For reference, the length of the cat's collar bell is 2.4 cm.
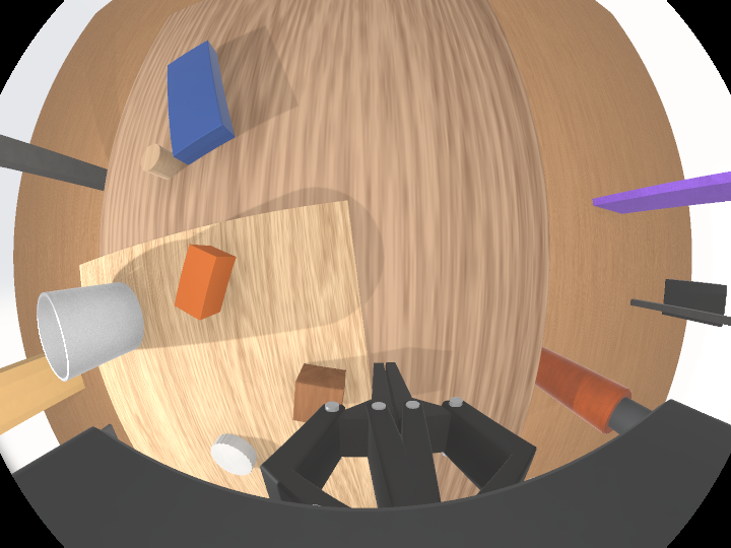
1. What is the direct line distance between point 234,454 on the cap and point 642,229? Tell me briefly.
Roughly 263.6 cm in a straight line.
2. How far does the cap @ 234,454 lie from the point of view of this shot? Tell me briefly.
20 cm or so.
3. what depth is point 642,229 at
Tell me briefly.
Depth: 114.6 cm.
